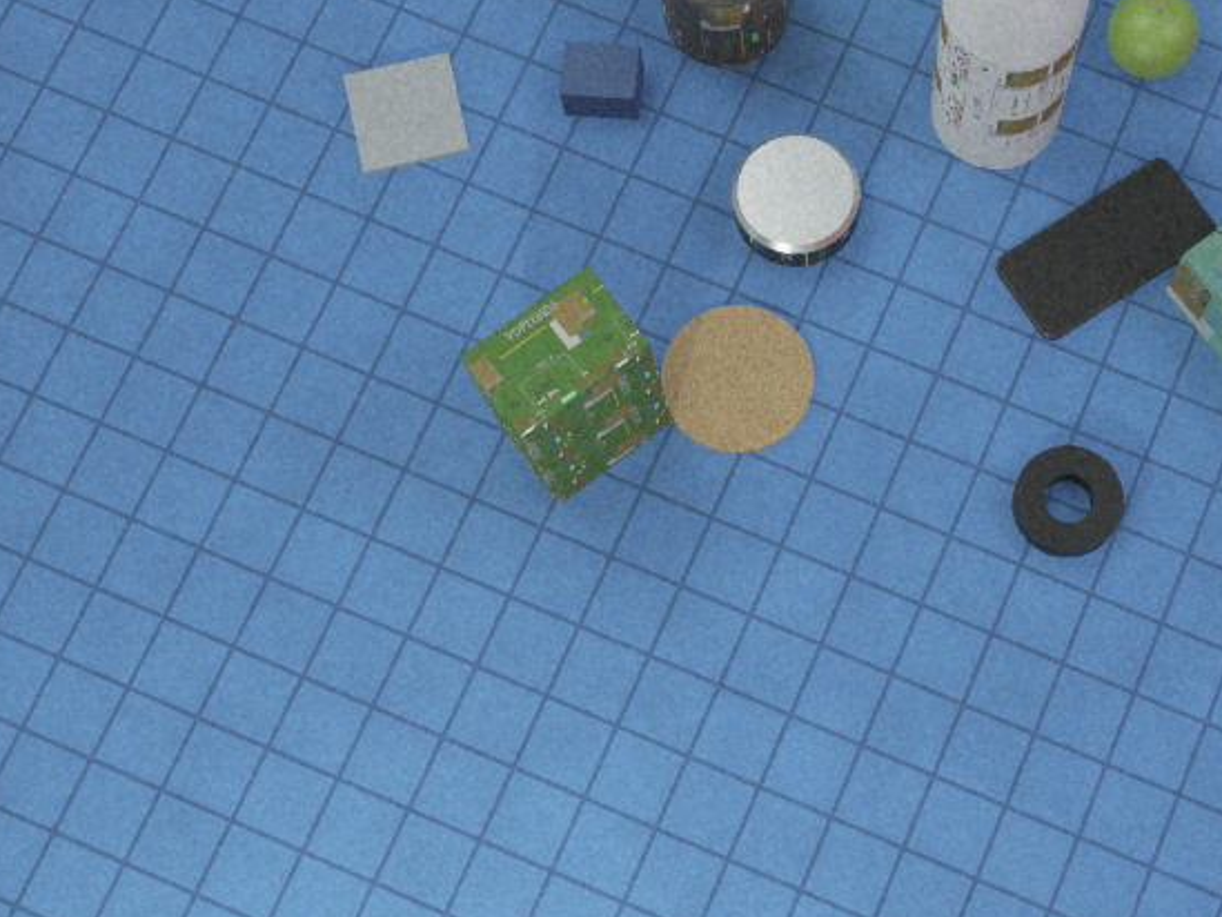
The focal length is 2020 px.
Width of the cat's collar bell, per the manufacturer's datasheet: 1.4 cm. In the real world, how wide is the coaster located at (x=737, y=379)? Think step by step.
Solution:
Depth ≈ 132.8 cm
Endpoints: (684, 432), (789, 327)
Apparent size = √((789 - 684)² + (432 - 327)²) = 148 px
True size = depth · apparent size / focal length = 132.8 · 148 / 2020 = 9.7 cm
